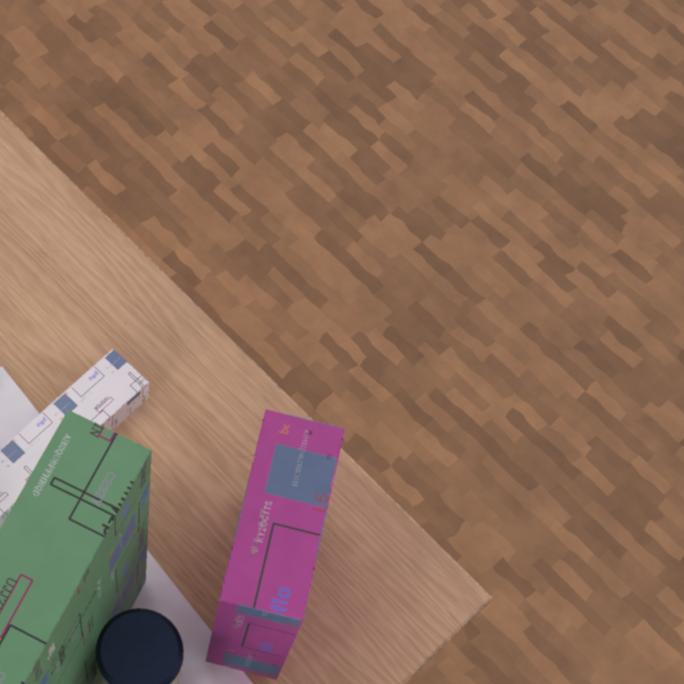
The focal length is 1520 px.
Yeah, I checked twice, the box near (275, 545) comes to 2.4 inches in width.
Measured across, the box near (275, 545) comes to 2.4 inches.
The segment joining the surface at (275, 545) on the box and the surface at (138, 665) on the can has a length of 5.7 inches.
